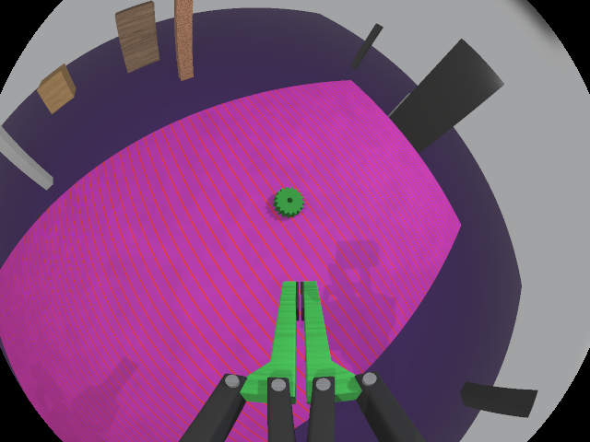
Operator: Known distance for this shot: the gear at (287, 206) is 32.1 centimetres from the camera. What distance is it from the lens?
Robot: The camera is 32.1 centimetres from the gear at (287, 206).
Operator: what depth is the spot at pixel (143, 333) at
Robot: 20.9 centimetres from the camera.
